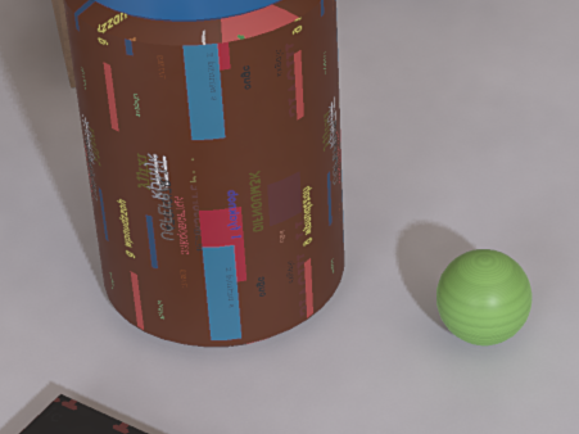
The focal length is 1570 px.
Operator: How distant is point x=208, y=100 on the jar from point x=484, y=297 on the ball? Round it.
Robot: 12 cm.
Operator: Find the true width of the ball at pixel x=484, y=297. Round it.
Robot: 3 cm.
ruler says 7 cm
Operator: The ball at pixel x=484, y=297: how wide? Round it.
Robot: 7 cm.
